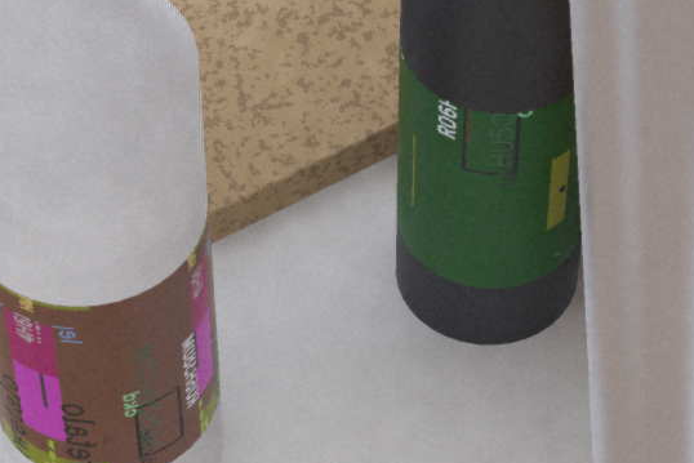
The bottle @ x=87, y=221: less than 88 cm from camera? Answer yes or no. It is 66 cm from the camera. Yes
